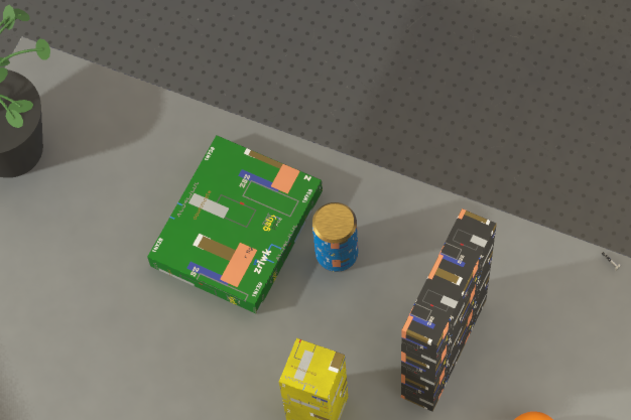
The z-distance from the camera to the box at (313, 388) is 2.36 m.
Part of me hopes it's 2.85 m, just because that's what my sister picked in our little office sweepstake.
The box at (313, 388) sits 2.36 m from the camera.
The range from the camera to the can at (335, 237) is 2.52 m.
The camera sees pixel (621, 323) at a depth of 2.58 m.
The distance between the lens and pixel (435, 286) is 2.3 m.
